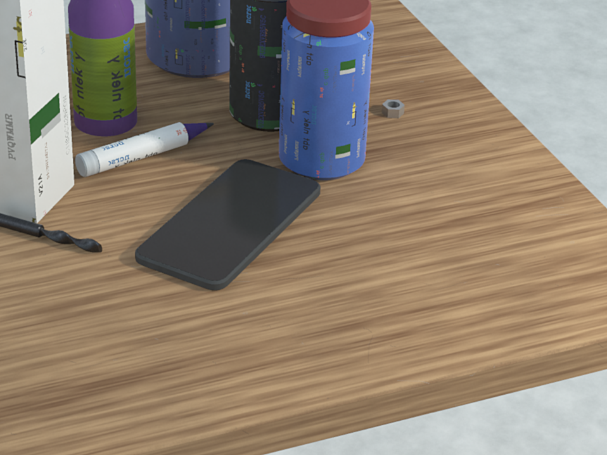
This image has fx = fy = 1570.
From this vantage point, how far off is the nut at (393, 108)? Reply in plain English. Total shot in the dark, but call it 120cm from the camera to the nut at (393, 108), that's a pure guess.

The nut at (393, 108) has a depth from the camera of 128.7cm.

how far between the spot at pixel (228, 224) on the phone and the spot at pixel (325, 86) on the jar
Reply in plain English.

The spot at pixel (228, 224) on the phone and the spot at pixel (325, 86) on the jar are 12.5cm apart.

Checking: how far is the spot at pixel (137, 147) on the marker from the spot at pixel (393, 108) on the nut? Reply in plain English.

A straight line from the spot at pixel (137, 147) on the marker to the spot at pixel (393, 108) on the nut would be 21.8cm long.

